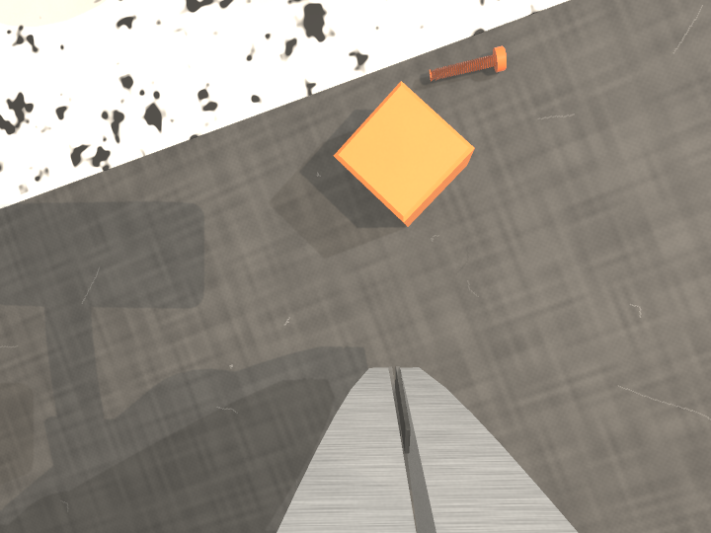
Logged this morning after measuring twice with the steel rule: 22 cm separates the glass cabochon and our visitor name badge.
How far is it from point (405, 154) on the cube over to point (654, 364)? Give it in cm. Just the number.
10.7
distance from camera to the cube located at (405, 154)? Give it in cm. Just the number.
13.5
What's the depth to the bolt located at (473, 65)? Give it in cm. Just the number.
15.5
